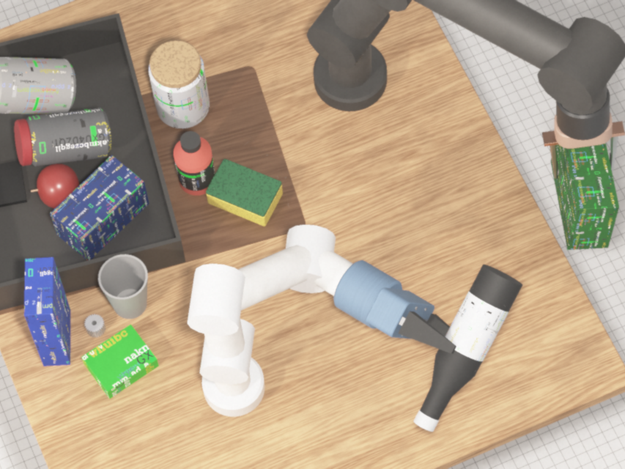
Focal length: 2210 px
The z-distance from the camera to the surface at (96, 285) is 326 cm.
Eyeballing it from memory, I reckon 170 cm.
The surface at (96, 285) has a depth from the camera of 326 cm.
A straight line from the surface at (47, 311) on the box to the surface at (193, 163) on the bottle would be 34 cm long.
